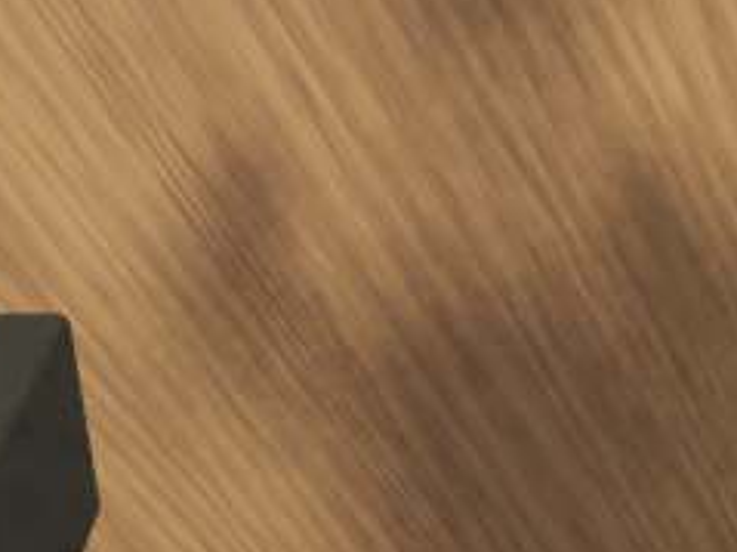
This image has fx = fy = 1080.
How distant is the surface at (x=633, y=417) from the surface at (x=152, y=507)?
They're about 0.128 m apart.
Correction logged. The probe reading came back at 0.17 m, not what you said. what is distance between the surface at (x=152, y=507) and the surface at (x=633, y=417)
I get 0.17 m.
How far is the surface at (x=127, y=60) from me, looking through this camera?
That's 0.3 m.
